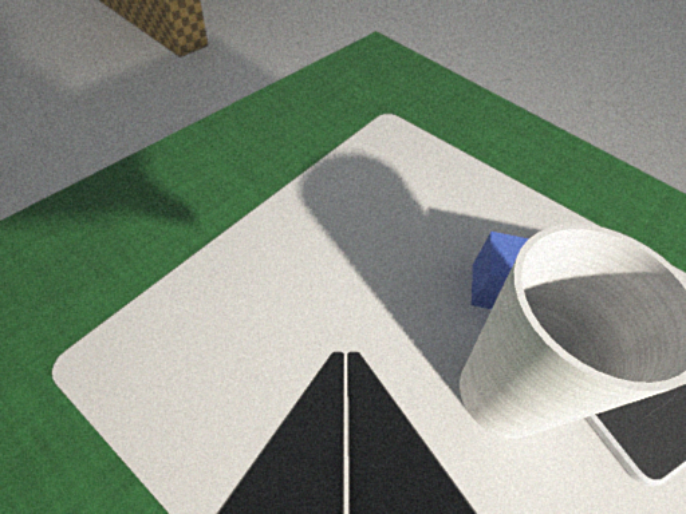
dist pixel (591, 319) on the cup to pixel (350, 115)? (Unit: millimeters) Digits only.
272
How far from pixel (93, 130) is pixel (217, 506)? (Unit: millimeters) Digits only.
1526
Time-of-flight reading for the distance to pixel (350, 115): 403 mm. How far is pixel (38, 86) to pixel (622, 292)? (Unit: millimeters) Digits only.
1902
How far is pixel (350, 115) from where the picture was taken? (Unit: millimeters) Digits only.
403
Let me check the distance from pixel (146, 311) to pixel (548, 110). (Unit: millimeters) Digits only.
1780
